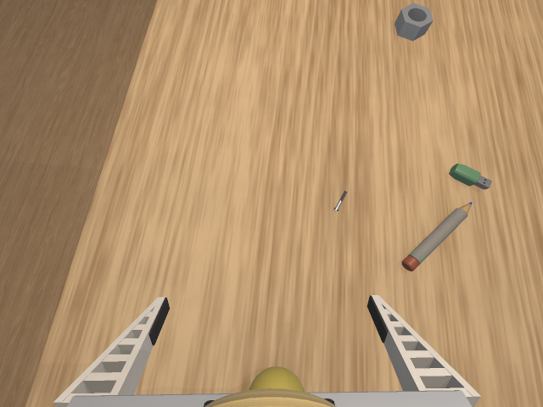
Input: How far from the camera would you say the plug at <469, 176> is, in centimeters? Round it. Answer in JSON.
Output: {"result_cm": 23}
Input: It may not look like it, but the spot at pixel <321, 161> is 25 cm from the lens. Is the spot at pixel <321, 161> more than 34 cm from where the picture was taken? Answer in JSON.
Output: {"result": false}
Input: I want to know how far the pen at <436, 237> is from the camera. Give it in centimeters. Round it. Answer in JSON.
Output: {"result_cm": 22}
